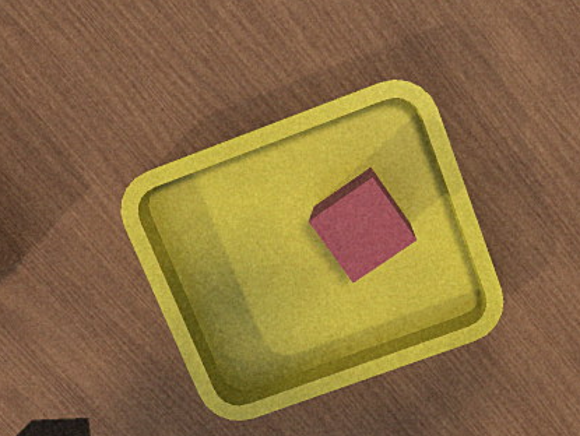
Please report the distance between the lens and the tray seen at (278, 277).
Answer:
274 millimeters
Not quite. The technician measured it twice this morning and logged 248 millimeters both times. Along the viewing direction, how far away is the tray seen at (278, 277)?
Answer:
248 millimeters
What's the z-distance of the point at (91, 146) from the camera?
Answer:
248 millimeters
